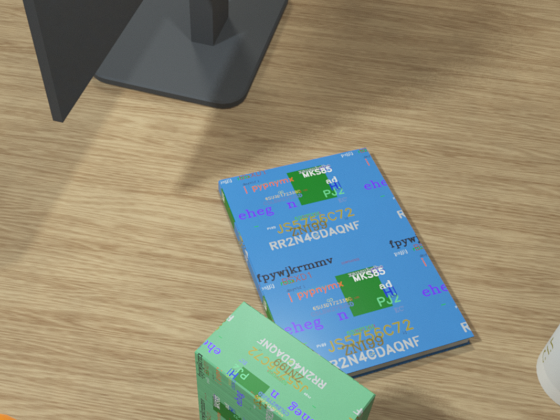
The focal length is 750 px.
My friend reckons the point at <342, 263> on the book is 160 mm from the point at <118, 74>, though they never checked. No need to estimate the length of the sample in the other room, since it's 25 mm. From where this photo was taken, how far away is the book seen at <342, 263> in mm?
624
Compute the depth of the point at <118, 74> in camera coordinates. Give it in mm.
765
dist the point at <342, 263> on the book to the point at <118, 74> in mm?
319
